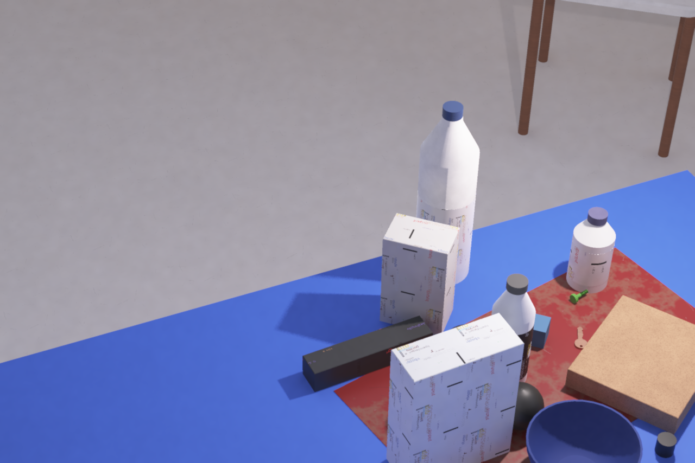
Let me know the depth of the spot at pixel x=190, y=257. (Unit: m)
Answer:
about 3.2 metres
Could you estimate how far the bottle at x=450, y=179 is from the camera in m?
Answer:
about 1.93 metres
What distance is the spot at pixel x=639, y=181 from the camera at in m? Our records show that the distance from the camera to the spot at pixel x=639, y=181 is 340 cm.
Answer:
3.4 metres
